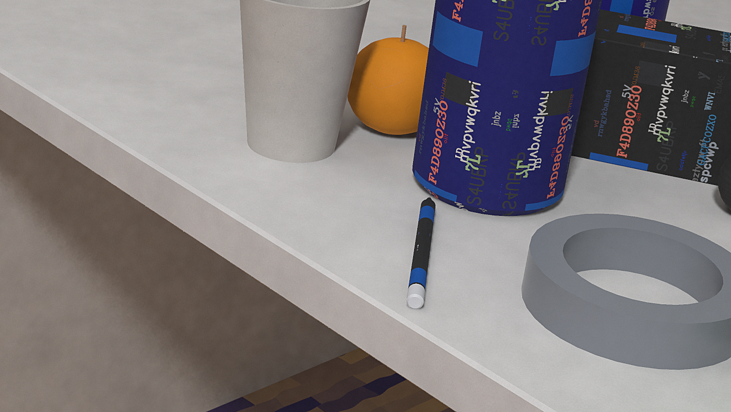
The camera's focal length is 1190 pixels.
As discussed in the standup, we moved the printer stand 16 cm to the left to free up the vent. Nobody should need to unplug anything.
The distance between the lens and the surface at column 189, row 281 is 139.5 cm.
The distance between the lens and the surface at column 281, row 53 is 65.5 cm.
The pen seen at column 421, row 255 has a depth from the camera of 58.5 cm.
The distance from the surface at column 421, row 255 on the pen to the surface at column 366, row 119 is 16.6 cm.
